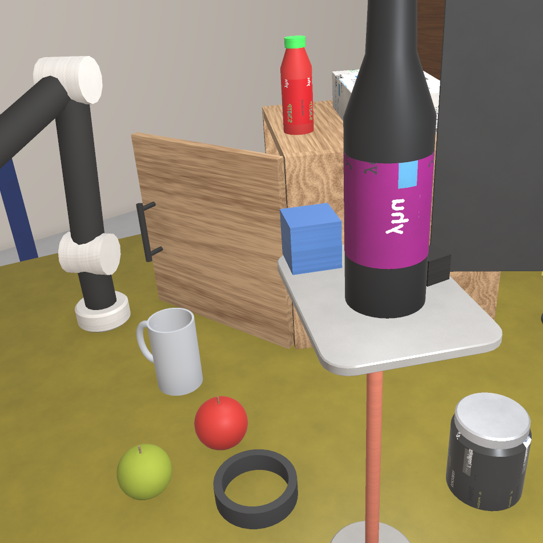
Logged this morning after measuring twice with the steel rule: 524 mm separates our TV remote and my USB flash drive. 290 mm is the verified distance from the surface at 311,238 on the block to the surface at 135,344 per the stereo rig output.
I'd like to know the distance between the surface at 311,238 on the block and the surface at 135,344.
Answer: It comes to 290 mm.
